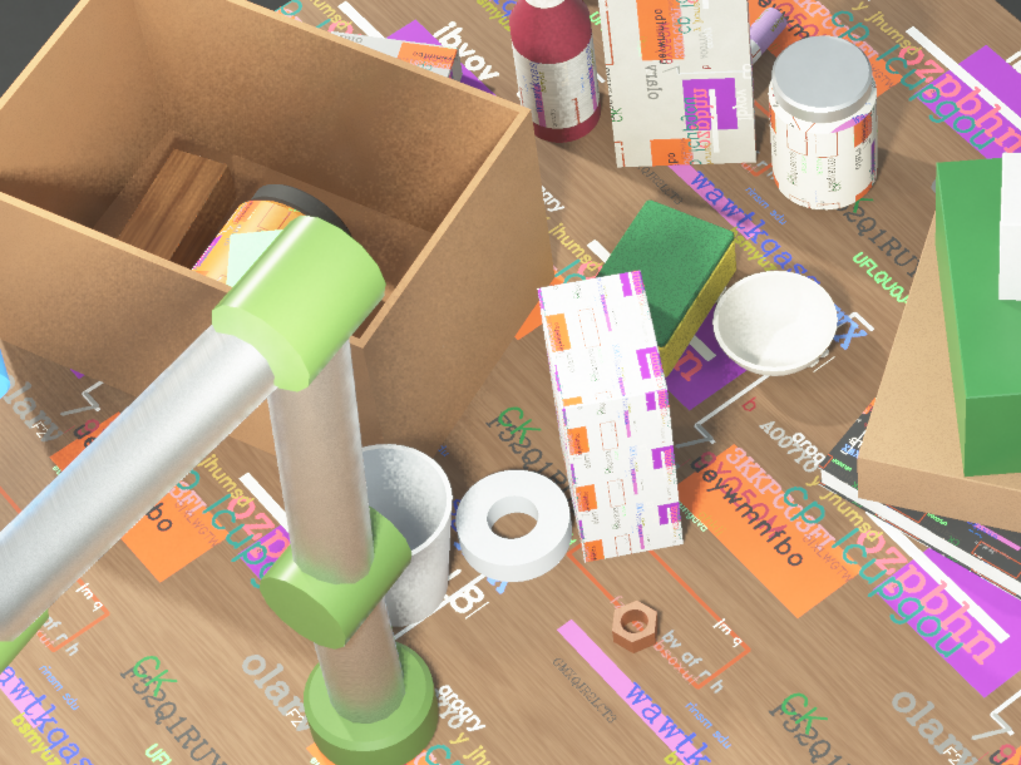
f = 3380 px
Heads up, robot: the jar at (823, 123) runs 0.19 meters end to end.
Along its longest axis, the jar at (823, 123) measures 0.19 meters.
